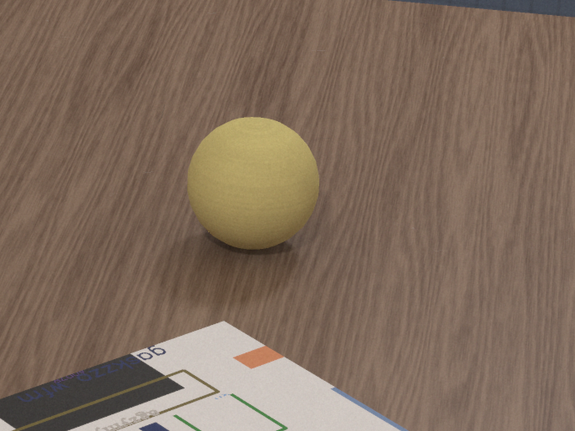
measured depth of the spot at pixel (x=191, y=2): 43 in
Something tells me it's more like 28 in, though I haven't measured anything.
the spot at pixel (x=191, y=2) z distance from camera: 43 in
